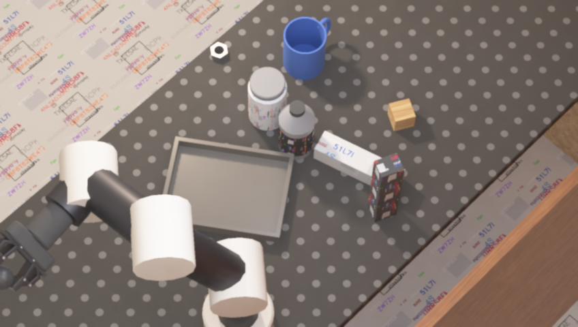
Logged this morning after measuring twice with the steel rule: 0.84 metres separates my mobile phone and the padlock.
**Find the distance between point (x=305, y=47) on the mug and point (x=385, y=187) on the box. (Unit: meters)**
around 0.43 metres

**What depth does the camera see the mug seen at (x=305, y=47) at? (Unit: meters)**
around 3.15 metres

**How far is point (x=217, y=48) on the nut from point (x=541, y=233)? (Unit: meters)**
around 0.85 metres

